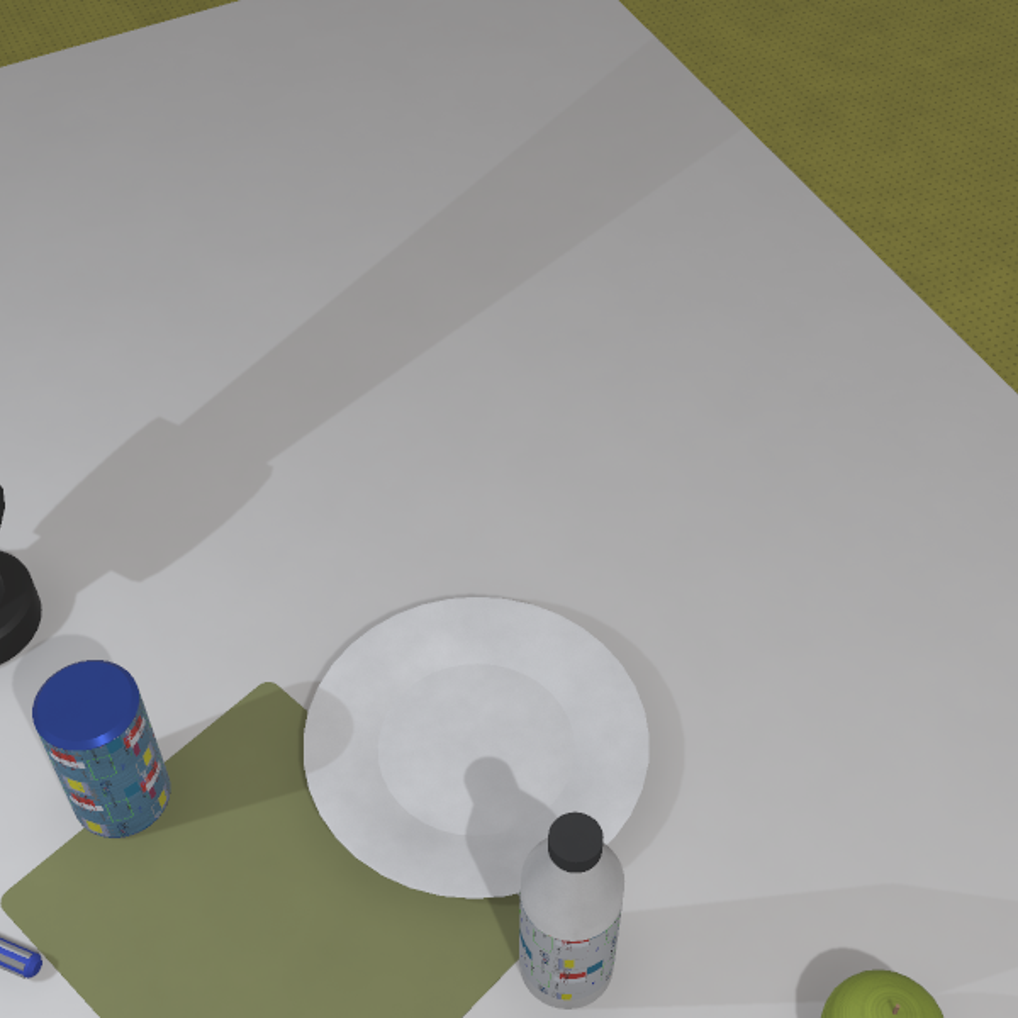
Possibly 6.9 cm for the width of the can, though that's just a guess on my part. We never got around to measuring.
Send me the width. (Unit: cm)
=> 6.2
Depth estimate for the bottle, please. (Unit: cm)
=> 84
